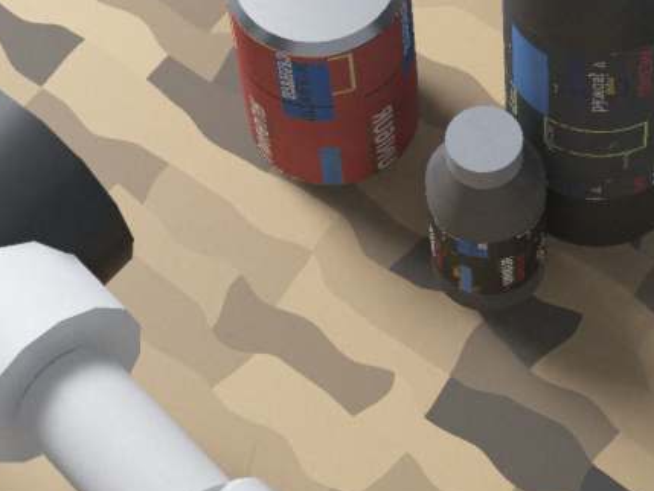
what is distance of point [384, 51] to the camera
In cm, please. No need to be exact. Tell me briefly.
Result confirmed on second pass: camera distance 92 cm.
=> The camera is 92 cm from point [384, 51].
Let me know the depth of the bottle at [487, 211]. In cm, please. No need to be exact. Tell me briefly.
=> The depth is 90 cm.
